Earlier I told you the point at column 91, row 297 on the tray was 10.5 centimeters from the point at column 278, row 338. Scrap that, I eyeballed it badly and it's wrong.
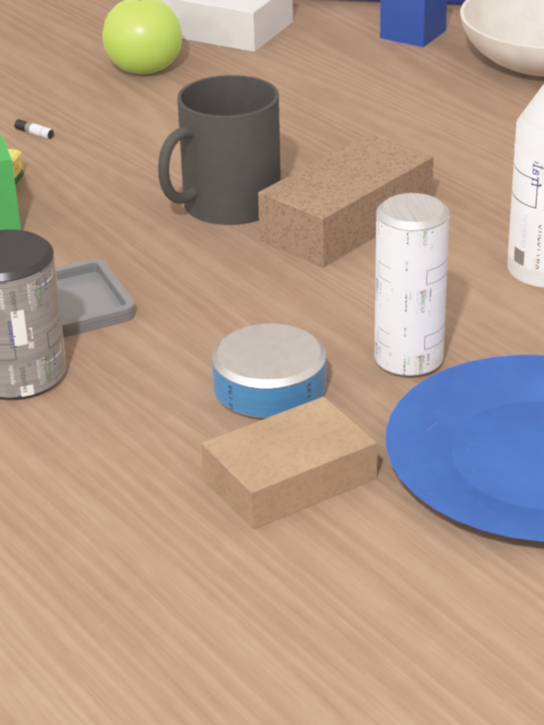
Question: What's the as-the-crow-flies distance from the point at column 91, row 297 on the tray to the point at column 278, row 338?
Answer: approx. 19.7 centimeters

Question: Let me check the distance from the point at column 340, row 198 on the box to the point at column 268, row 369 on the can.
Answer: approx. 24.8 centimeters

